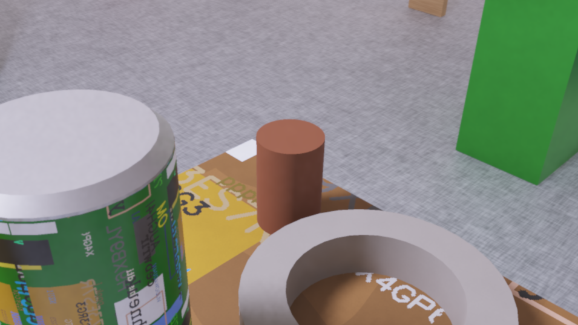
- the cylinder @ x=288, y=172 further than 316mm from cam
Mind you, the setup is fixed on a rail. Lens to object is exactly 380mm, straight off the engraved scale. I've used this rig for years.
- yes
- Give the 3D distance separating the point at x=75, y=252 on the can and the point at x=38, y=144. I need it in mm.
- Between the point at x=75, y=252 on the can and the point at x=38, y=144, the distance is 41mm.
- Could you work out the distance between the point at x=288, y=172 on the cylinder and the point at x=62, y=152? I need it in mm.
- The point at x=288, y=172 on the cylinder and the point at x=62, y=152 are 189mm apart.
